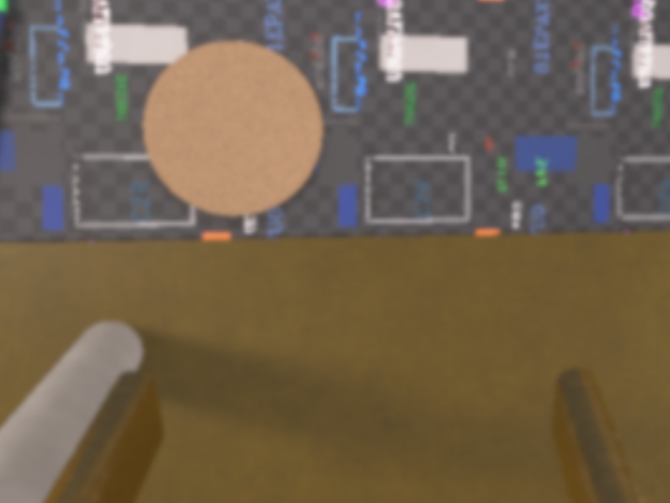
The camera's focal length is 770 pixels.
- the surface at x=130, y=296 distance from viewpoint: 117 cm
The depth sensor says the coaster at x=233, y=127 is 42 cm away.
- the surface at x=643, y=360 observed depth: 124 cm
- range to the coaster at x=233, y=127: 42 cm
